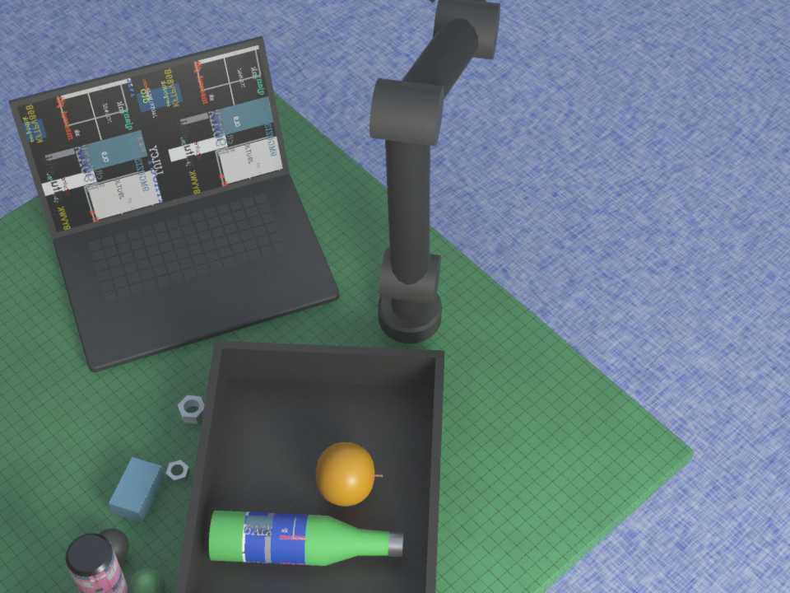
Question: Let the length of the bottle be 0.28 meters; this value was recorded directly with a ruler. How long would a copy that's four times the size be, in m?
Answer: 1.12

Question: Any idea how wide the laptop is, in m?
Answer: 0.43

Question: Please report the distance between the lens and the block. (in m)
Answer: 2.05

